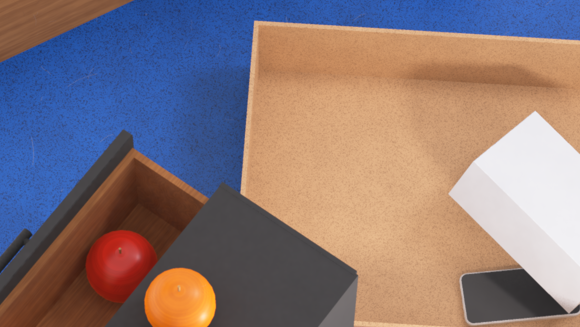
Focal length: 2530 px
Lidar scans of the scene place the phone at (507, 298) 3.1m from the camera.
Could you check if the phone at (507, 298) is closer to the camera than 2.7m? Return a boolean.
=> false
